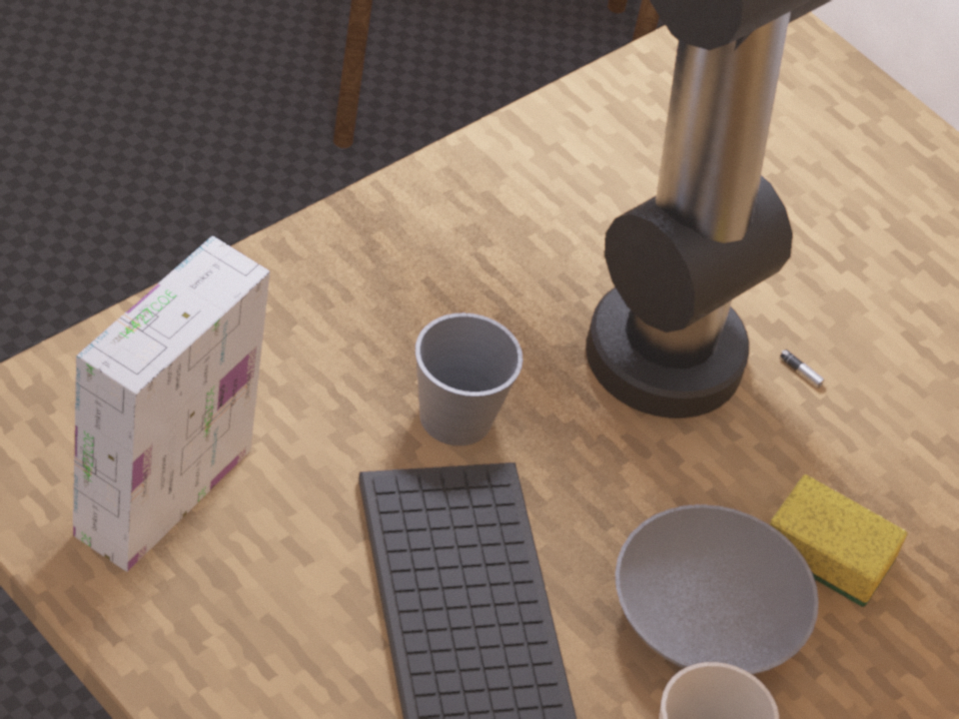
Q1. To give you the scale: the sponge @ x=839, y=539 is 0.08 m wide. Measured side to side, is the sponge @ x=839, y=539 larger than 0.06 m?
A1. Yes.

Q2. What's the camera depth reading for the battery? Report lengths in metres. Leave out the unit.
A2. 2.43

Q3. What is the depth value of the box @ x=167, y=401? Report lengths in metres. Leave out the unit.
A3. 2.04

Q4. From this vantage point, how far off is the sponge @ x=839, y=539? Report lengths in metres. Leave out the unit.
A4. 2.25

